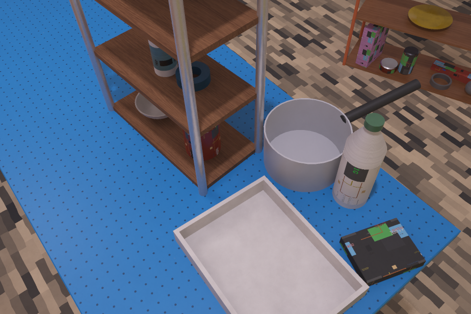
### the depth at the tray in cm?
about 76 cm

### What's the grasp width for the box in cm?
about 12 cm

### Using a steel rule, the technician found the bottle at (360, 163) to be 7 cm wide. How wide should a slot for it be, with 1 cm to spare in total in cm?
8 cm

